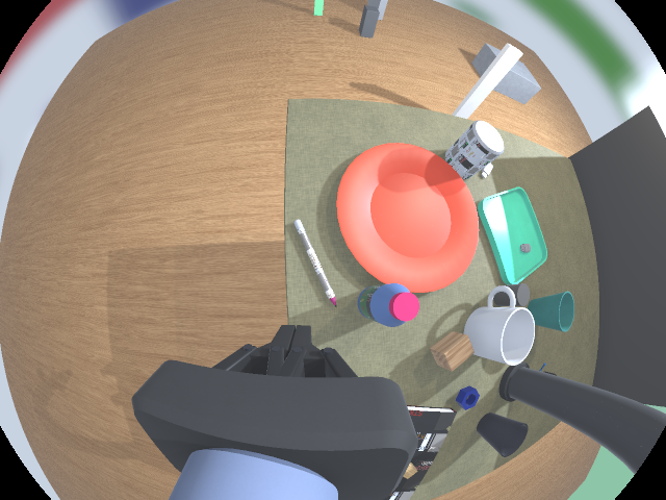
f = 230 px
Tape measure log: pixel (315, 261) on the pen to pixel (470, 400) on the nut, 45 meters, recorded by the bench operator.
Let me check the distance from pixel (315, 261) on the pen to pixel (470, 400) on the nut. I think there's been a mix-up: it looks like 0.385 meters, not 45 meters.
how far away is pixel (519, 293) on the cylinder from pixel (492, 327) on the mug 0.094 meters
